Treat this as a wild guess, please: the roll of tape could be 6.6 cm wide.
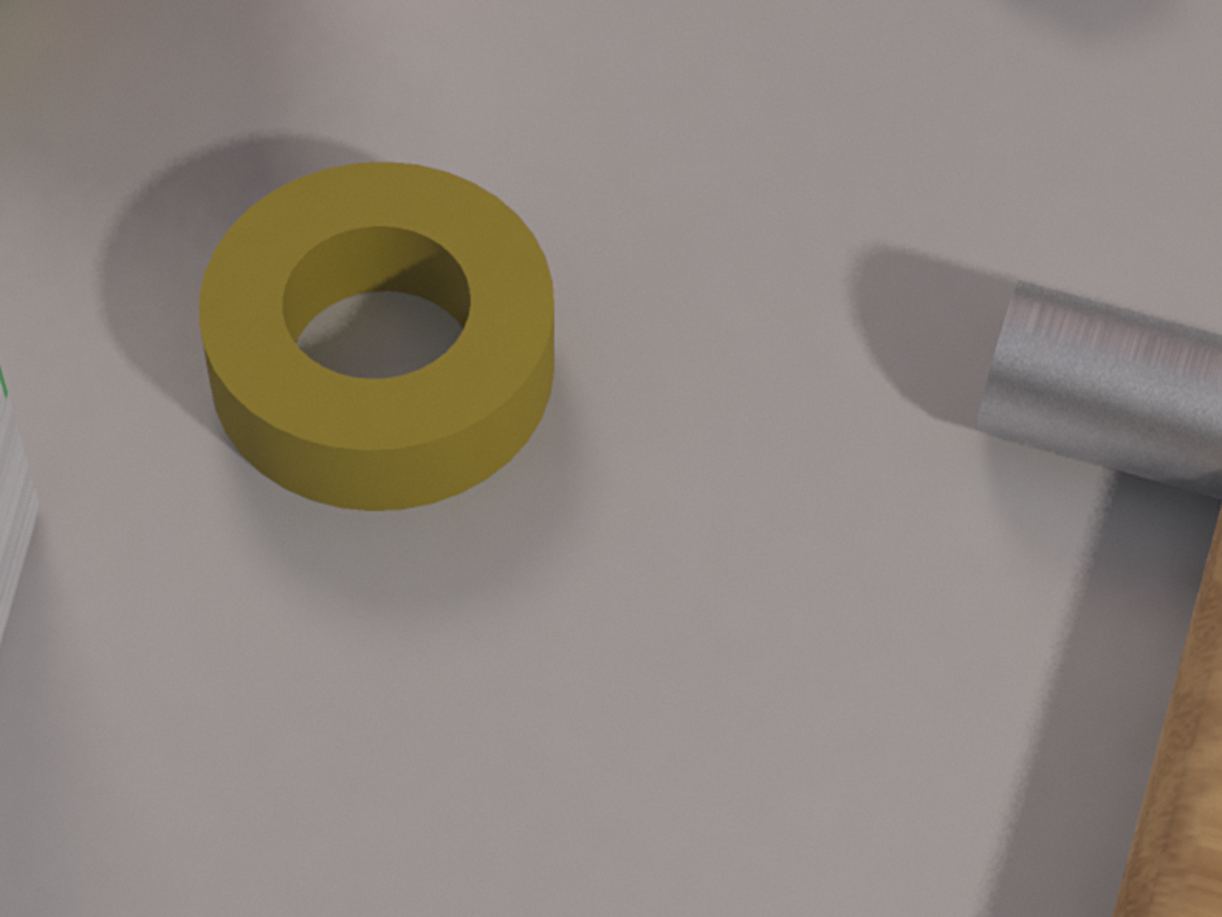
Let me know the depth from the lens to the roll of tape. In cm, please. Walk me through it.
True size ≈ 5.9 cm
Opposite edges: (202, 336), (553, 336)
Apparent size = 553 - 202 = 351 px
Focal length ≈ 2940 px
Depth = focal length * true size / apparent size = 2940 * 5.9 / 351 = 49.4 cm
